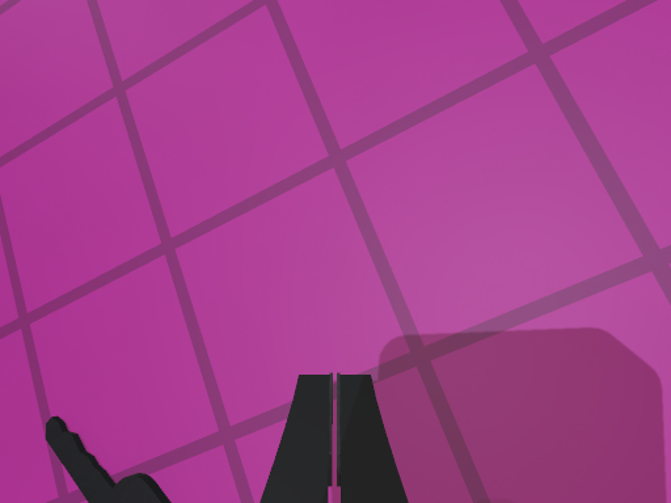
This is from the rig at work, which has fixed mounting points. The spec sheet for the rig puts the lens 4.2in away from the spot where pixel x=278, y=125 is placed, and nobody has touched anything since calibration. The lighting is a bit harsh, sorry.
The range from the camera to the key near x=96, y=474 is 4.2in.
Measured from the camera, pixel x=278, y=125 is 4.2in away.
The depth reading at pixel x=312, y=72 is 4.2in.
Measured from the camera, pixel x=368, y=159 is 3.9in away.
